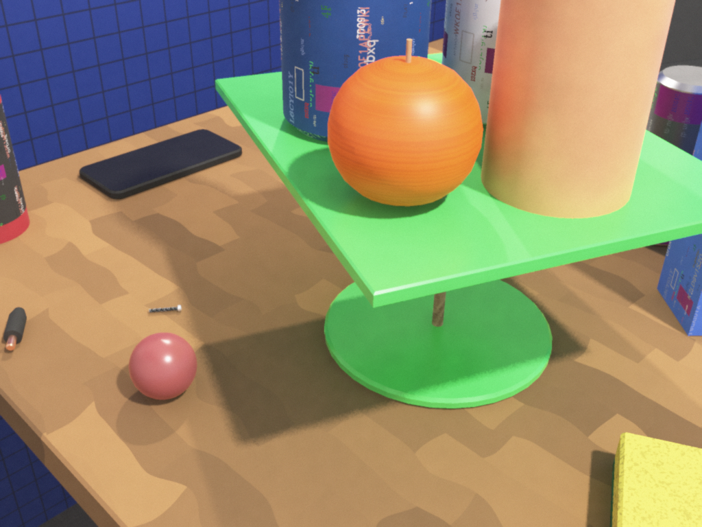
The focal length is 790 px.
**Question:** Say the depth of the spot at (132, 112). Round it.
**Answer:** 103 centimeters

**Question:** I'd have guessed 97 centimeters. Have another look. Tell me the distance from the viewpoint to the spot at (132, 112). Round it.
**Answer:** 103 centimeters

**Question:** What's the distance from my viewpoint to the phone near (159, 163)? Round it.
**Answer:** 73 centimeters

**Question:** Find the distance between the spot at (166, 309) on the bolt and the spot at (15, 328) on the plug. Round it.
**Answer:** 10 centimeters

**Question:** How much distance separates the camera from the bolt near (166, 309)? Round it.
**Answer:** 55 centimeters

